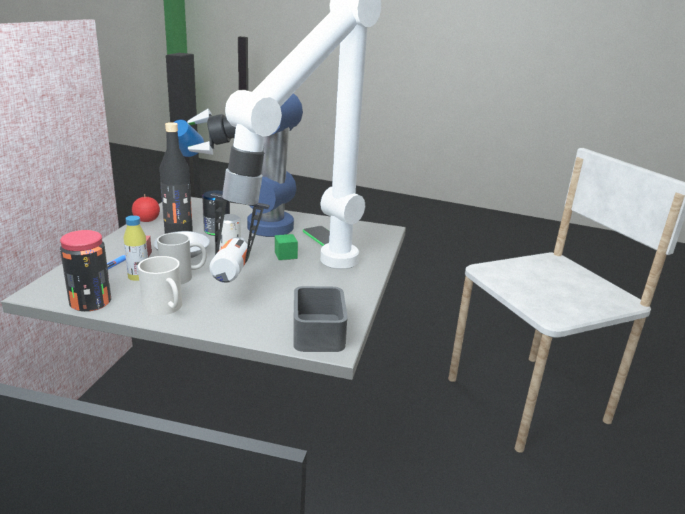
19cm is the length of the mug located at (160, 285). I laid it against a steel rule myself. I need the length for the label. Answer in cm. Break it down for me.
Real size = 19.0 cm (from the question)
There's nothing to calculate: the length is 19.0 cm.
